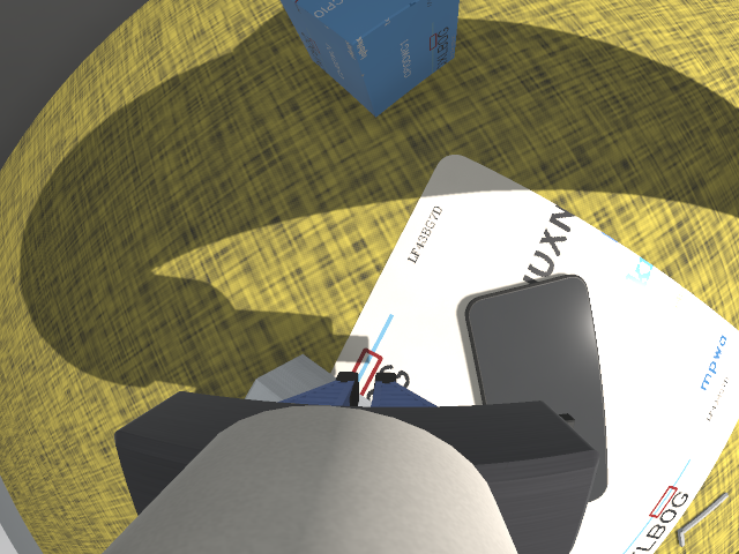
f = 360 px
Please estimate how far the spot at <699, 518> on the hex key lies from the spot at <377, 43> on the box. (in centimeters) 40.2
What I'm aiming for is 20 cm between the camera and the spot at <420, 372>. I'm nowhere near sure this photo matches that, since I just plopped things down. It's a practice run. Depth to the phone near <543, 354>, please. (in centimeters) 18
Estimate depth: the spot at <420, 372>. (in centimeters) 19.8
